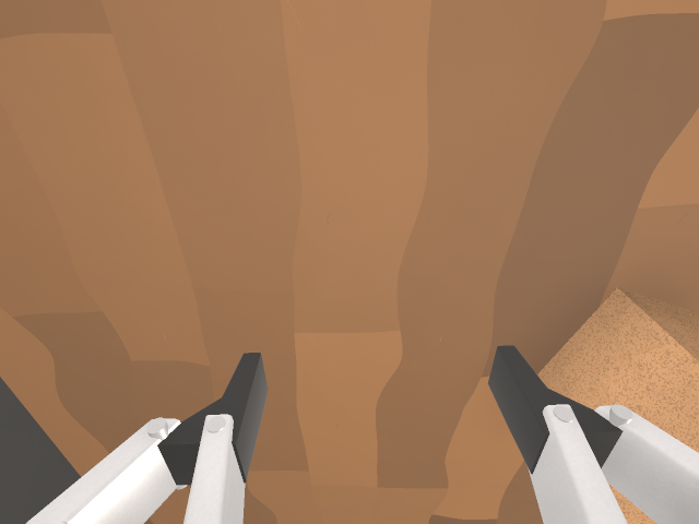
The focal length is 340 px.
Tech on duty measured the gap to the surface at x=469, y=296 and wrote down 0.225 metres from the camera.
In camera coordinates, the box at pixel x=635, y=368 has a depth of 0.194 metres.
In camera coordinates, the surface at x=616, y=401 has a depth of 0.198 metres.
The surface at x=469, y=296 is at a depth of 0.225 metres.
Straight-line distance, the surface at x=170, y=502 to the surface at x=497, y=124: 0.484 metres.
